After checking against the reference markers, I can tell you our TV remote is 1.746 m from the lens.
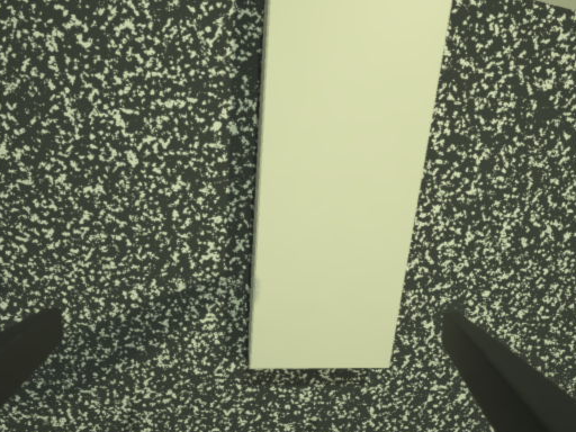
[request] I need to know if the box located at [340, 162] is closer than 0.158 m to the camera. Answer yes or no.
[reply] no
